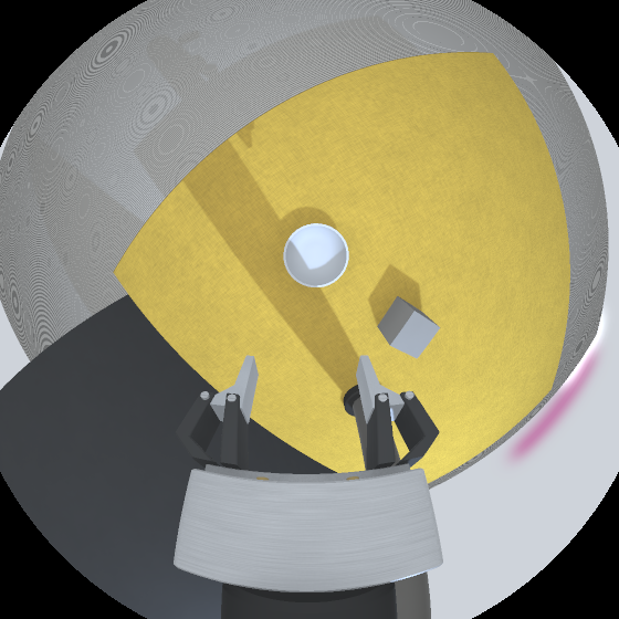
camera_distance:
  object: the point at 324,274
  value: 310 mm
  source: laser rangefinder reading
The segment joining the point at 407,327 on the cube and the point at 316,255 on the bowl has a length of 166 mm.
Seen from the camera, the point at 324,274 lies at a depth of 310 mm.
